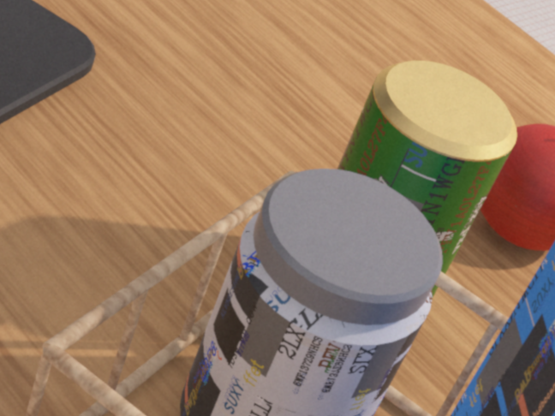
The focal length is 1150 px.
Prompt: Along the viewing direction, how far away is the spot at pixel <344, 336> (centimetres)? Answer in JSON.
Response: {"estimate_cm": 39.9}

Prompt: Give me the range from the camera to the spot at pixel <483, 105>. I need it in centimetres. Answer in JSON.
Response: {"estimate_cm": 49.2}

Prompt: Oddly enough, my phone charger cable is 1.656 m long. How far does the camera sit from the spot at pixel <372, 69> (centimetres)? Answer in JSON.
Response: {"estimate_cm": 72.3}

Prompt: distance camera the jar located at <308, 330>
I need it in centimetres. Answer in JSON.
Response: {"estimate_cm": 39.8}

